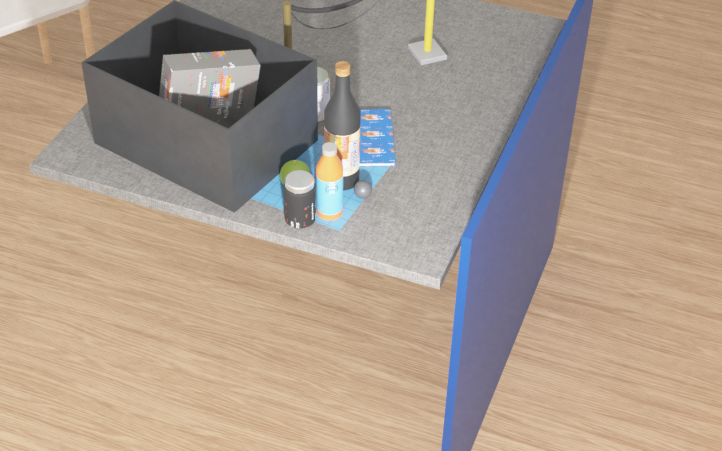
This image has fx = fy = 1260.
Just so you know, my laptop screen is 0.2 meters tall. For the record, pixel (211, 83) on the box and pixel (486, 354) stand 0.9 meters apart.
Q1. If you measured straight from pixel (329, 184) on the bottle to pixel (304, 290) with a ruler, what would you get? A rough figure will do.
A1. ~1 meter

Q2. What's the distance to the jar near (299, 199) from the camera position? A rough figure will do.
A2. ~2.5 meters

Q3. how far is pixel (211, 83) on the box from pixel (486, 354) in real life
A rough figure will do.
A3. 0.9 meters

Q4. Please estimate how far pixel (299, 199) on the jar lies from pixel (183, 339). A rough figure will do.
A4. ~1 meter

